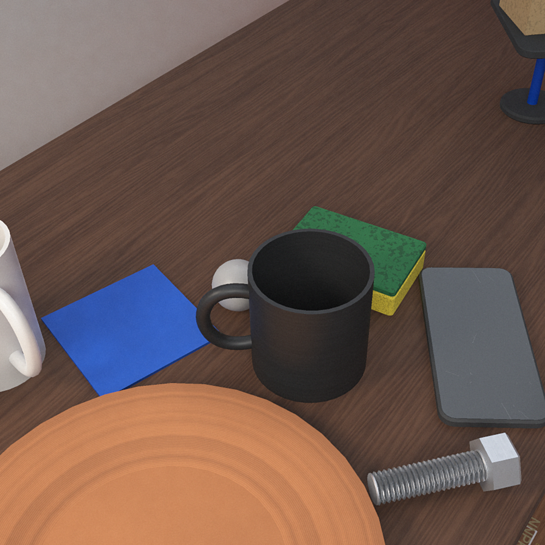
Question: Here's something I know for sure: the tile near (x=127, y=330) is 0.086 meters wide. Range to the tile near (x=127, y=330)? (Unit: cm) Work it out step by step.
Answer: Actual span ≈ 8.6 cm (from the question)
Edge pixels: (71, 359), (190, 302)
Span in the image = √((190 - 71)² + (359 - 302)²) = 132 px
Focal length ≈ 790 px
Distance = focal length · actual span / span in the image = 790 · 8.6 / 132 = 51.5 cm
